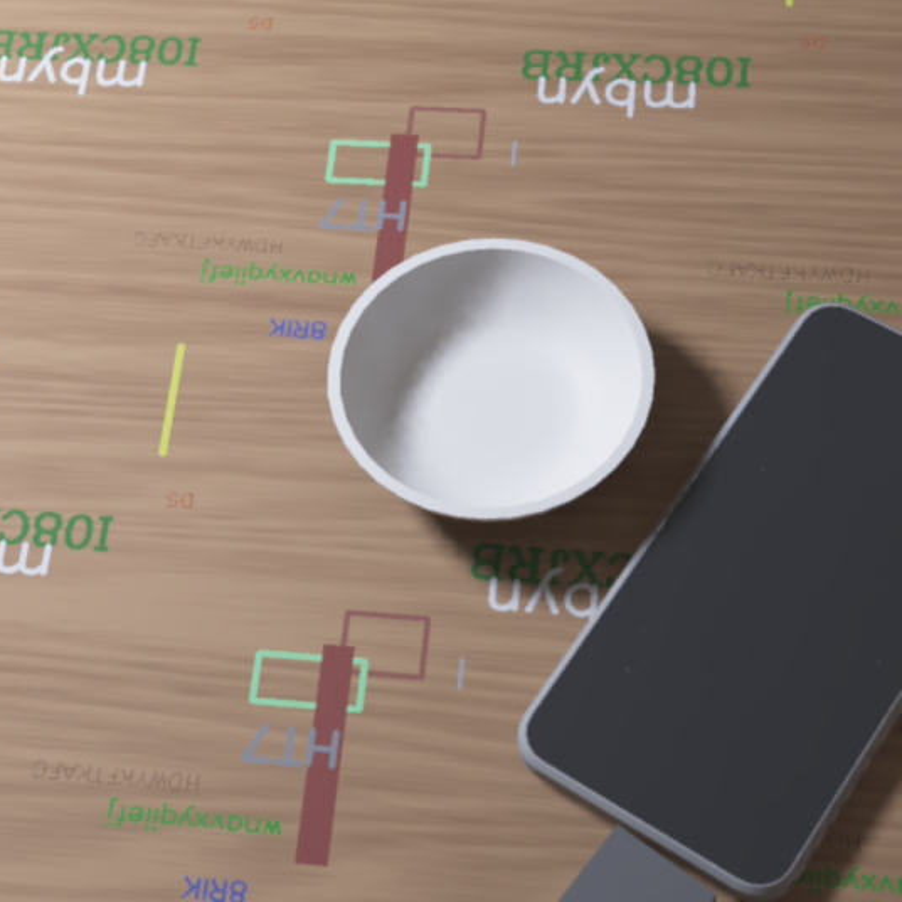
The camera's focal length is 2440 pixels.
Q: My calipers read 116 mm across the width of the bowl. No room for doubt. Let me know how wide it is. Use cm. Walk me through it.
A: Real size = 11.6 cm (from the question)
No estimate is needed, so the answer is 11.6 cm.
